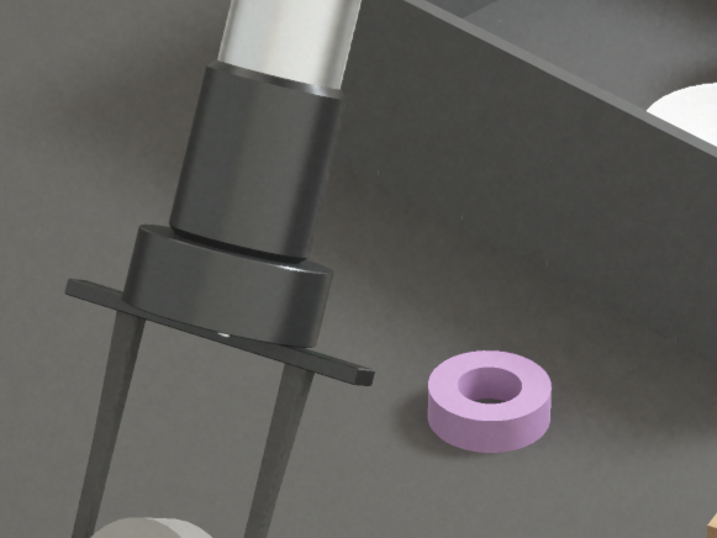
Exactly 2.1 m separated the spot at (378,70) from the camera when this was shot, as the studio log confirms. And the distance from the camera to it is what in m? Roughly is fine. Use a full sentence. The range from the camera to the spot at (378,70) is 2.1 m.
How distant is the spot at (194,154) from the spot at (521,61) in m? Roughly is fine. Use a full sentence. Taking depth into account, the spot at (521,61) and the spot at (194,154) are 0.7 m apart.
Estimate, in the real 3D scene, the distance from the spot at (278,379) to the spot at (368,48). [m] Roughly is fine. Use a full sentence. The straight-line distance between the spot at (278,379) and the spot at (368,48) is 0.2 m.
